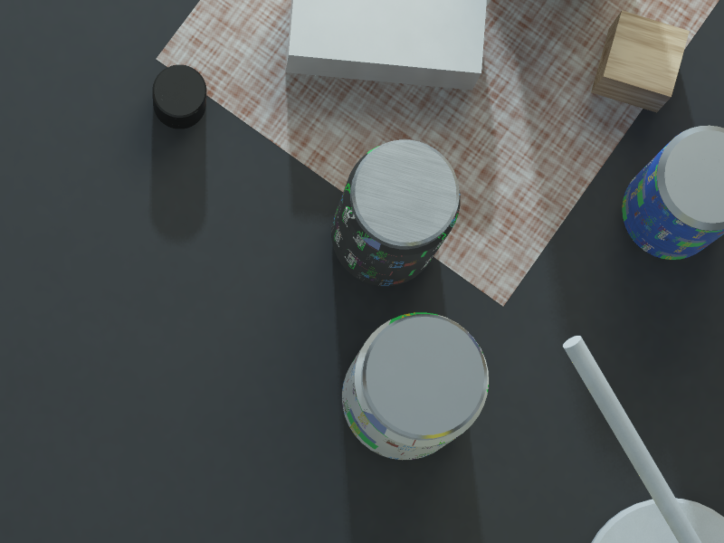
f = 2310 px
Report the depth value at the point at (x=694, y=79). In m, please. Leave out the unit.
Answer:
1.55
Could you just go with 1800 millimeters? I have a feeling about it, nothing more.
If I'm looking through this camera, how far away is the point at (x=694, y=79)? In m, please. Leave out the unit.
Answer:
1.55
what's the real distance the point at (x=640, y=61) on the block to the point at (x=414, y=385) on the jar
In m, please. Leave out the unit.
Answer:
0.29
